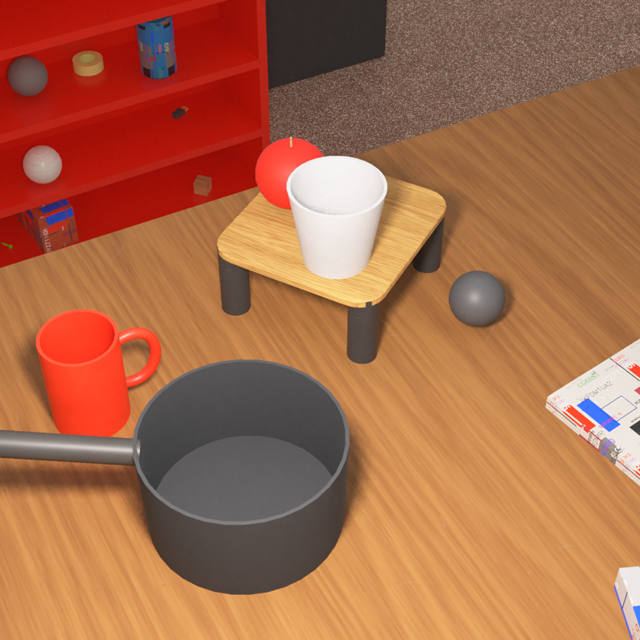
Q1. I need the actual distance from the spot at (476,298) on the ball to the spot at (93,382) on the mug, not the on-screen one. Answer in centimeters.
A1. About 36.5 centimetres, straight-line.

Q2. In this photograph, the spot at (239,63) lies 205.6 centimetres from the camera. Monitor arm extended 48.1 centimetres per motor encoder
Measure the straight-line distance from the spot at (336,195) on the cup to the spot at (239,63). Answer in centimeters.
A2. Straight line: 104.7 centimetres.

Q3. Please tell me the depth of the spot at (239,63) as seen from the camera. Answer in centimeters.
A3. It's 205.6 centimetres away.

